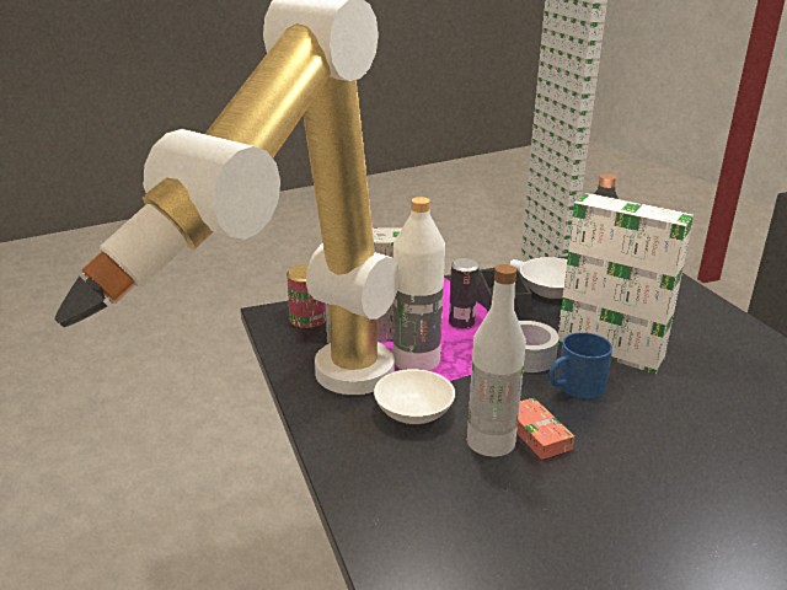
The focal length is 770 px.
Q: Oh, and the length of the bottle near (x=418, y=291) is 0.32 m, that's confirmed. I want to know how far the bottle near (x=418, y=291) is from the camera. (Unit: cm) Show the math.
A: True span = 32.0 cm (from the question)
Opposite edges: (417, 369), (420, 197)
Apparent span = √((420 − 417)² + (369 − 197)²) = 172 px
Depth = focal length × true span / apparent span = 770 × 32.0 / 172 = 143.3 cm
